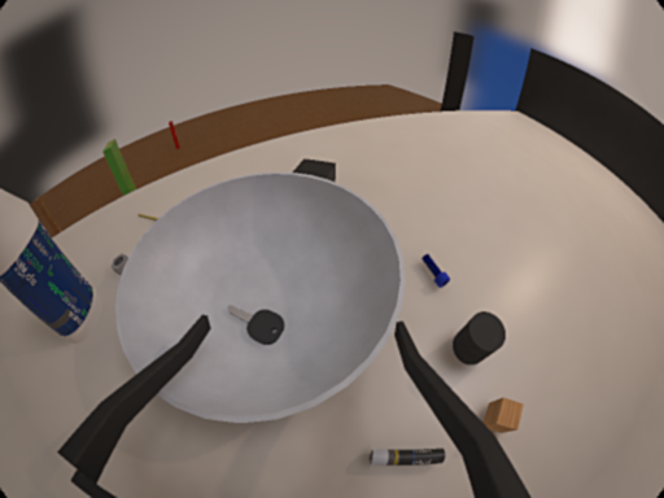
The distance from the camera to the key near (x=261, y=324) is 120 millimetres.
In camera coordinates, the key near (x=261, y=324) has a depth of 120 millimetres.
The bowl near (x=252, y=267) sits 147 millimetres from the camera.
